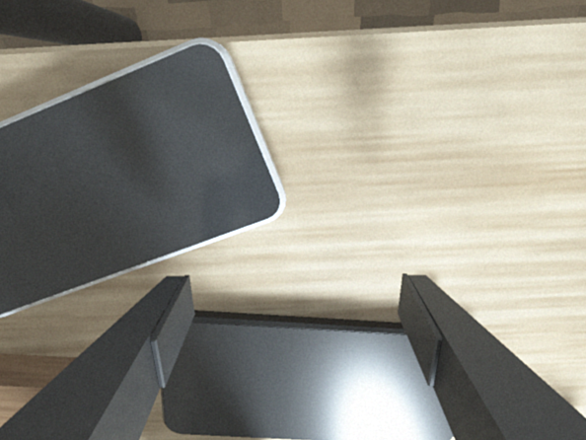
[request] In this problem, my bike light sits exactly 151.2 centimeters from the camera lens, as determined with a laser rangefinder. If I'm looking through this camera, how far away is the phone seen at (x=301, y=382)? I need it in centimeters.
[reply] 17.4
